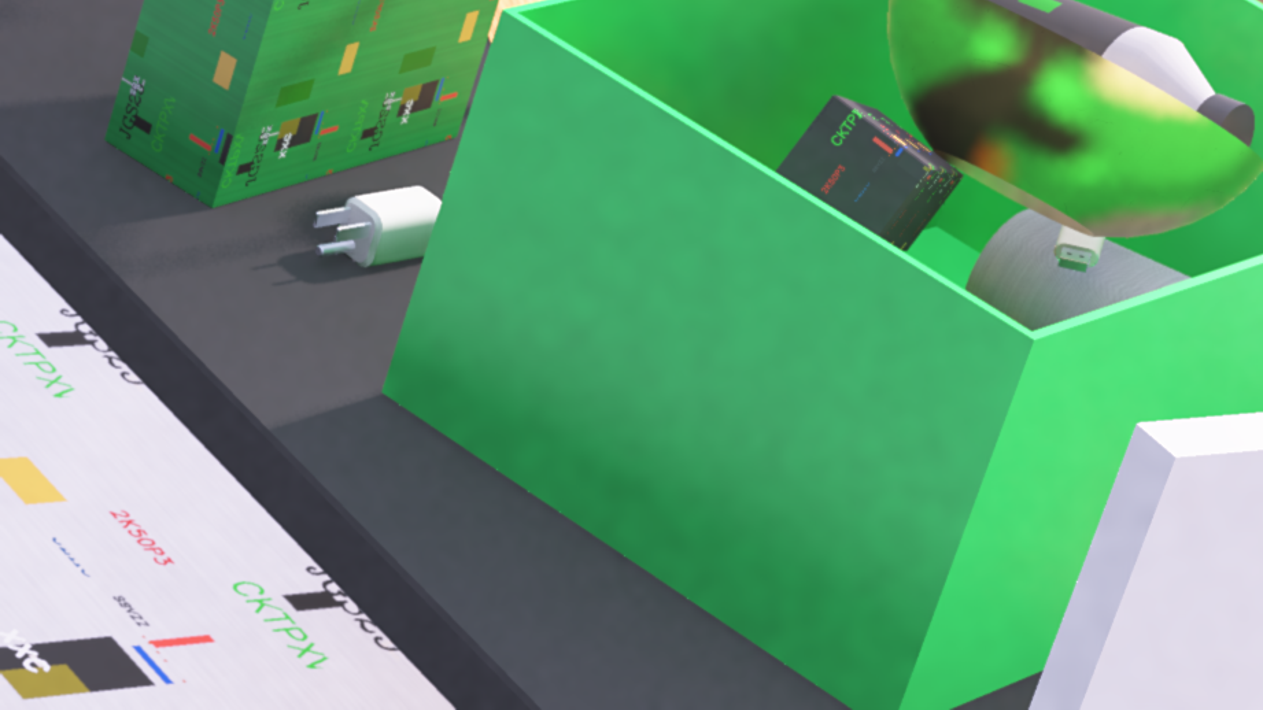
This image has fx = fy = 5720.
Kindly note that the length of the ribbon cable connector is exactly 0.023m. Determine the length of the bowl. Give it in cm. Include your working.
Depth ≈ 228.4 cm
Opposite edges: (889, 39), (1213, 211)
Size in the image = √((1213 − 889)² + (211 − 39)²) = 367 px
Real size = depth × size in the image ÷ focal length = 228.4 × 367 ÷ 5720 = 14.7 cm
